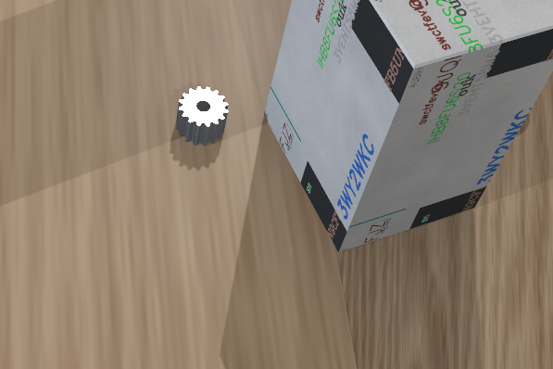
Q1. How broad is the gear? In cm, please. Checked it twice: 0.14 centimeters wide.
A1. 0.14 centimeters can't be right. It looks like about 2.2 centimeters.

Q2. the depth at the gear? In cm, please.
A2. 48.8 centimeters

